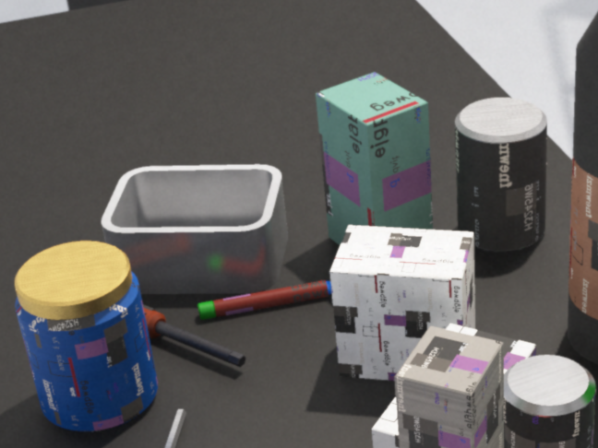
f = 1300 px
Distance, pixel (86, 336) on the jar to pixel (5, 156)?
Roughly 467 millimetres.
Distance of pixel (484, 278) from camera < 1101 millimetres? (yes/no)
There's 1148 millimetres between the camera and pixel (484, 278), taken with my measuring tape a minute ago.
no
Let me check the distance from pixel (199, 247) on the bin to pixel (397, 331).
It comes to 219 millimetres.
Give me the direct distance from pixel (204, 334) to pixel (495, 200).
Straight line: 281 millimetres.
